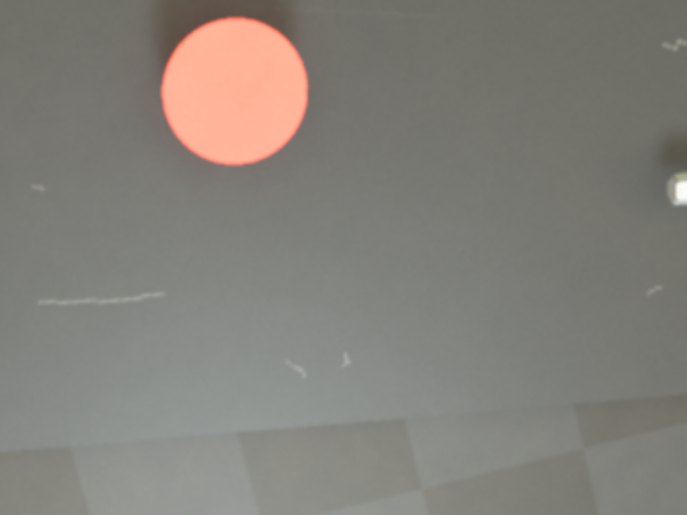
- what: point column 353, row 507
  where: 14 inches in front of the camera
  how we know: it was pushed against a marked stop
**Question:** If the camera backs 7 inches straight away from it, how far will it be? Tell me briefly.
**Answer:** That would be 21 inches.

